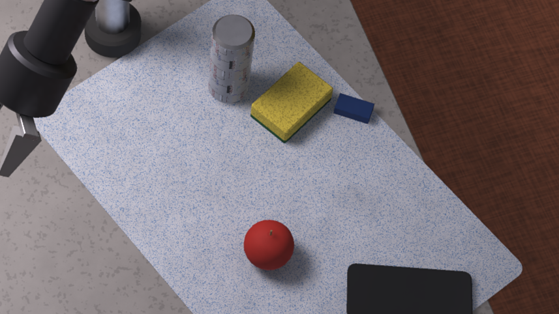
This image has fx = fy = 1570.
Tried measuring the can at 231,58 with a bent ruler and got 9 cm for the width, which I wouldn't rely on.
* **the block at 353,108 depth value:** 202 cm.
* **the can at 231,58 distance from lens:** 194 cm.
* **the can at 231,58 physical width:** 5 cm.
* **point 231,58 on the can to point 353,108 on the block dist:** 19 cm.
